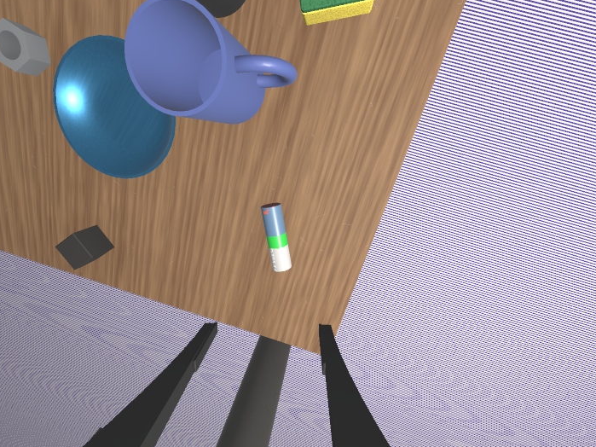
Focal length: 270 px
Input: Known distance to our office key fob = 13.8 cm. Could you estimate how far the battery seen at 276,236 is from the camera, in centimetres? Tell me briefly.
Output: About 27.7 cm from the camera.
